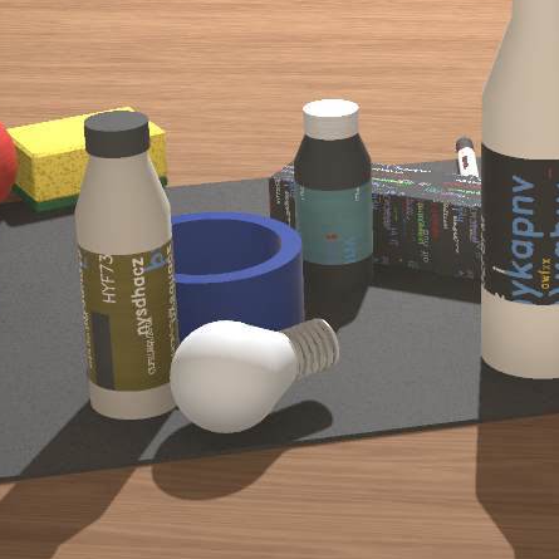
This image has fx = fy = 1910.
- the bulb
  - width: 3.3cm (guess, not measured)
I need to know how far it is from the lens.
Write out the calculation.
Physical span ~ 4.5 cm
Edges: (253, 327), (256, 424)
Span in pixels = sqrt((256 - 253)**2 + (424 - 327)**2) = 97 px
Distance from the camera = focal length * physical span / span in pixels = 1910 * 4.5 / 97 = 88.6 cm
